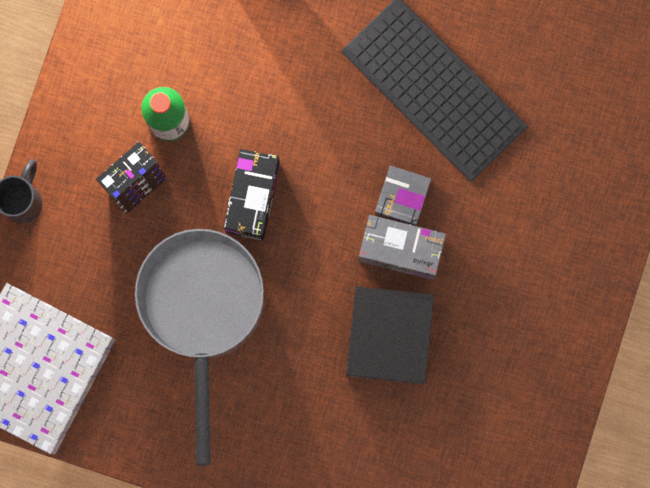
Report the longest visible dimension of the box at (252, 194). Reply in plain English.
Around 0.13 m long.
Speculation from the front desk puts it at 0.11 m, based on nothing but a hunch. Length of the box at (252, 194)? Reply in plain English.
I'd put the box at (252, 194) at 0.13 m.
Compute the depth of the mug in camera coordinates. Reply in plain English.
About 3.14 m.
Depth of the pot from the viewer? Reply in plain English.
The camera is 3.12 m from the pot.
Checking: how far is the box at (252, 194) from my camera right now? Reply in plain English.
Depth: 3.07 m.
